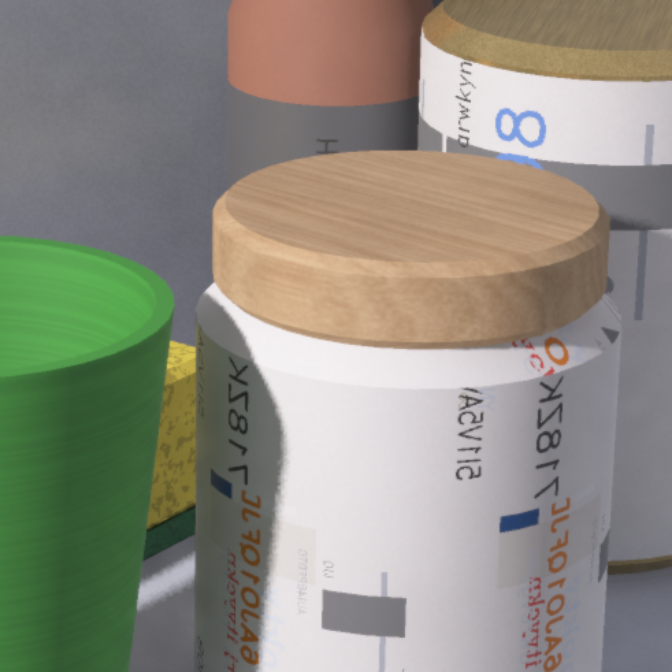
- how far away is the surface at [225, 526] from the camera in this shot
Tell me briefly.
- The camera is 48.4 centimetres from the surface at [225, 526].
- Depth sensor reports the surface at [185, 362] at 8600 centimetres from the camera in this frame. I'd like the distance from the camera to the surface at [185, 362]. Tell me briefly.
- 8600 centimetres can't be right. It looks like about 57.6 centimetres.
